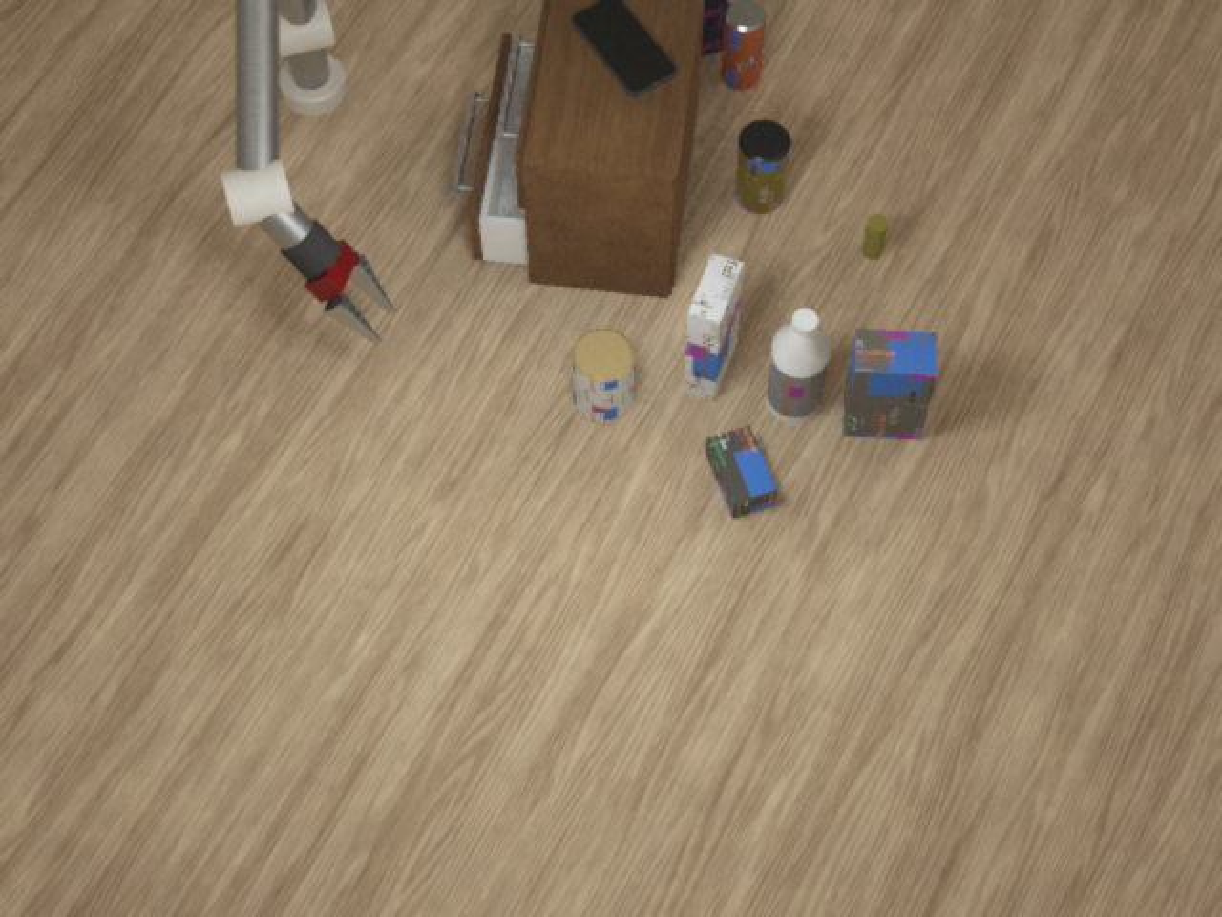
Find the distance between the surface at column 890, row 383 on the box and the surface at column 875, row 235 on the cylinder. 0.27 m
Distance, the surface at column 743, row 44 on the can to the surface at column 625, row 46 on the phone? 0.27 m
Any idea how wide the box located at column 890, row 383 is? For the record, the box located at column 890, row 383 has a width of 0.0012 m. Roughly 0.1 m. The 0.0012 m figure must have the wrong number or unit.
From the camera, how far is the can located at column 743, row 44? 2.89 m
